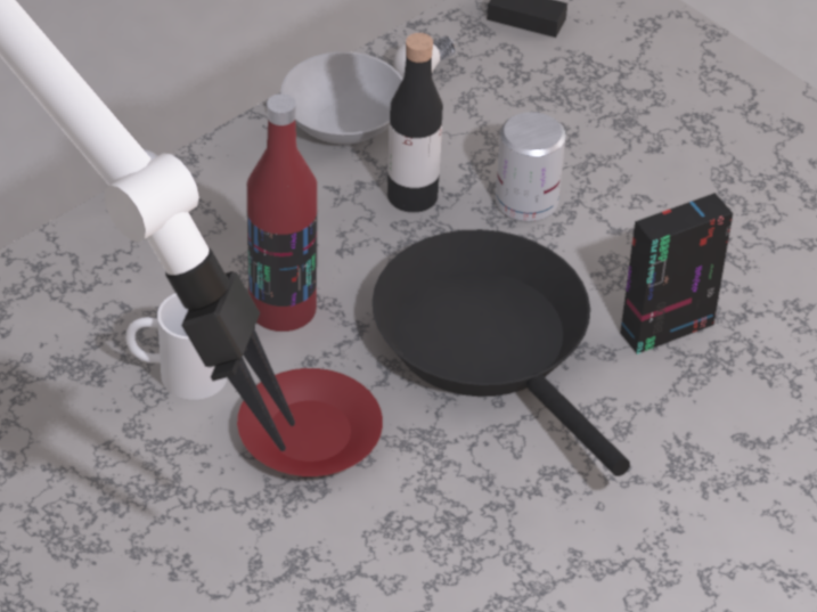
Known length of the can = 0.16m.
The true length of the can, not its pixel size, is 0.16m.
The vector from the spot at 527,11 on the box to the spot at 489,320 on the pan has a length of 0.66m.
